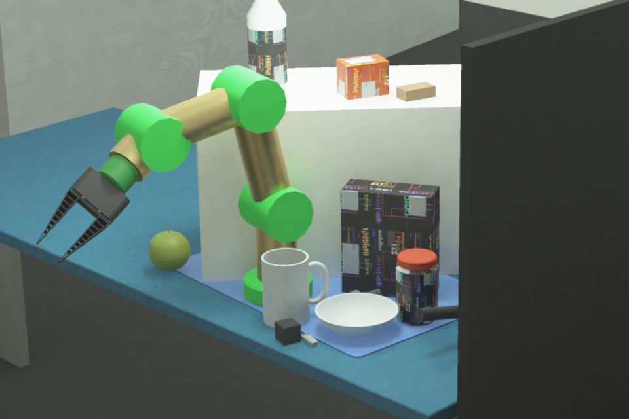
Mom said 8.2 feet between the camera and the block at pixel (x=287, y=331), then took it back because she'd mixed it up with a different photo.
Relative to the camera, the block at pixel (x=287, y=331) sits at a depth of 9.2 feet.
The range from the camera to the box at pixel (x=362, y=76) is 9.8 feet.
